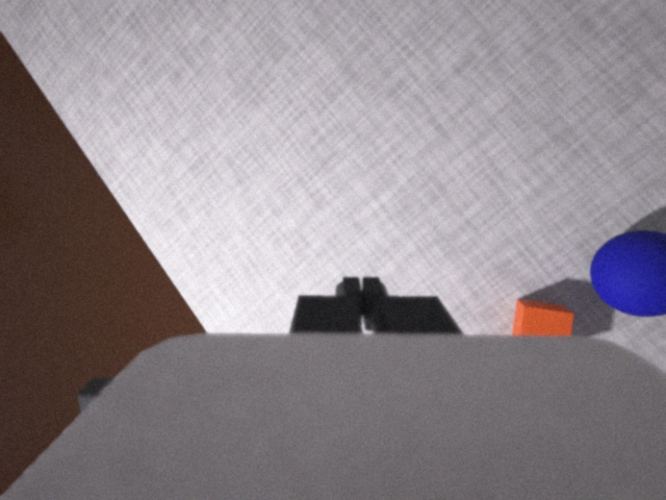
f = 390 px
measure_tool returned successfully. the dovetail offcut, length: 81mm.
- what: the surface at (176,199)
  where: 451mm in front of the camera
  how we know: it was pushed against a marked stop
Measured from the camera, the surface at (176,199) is 451mm away.
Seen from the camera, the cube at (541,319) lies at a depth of 313mm.
